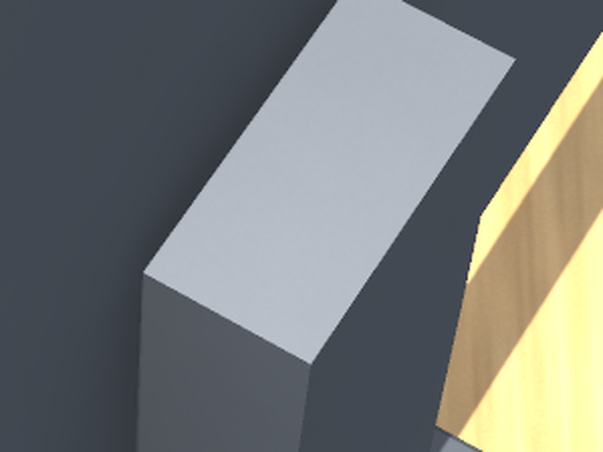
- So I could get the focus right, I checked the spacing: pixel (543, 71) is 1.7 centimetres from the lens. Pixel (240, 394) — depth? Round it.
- 43 centimetres
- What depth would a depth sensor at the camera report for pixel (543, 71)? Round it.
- Roughly 62 centimetres. The 1.7 centimetres figure must have the wrong number or unit.
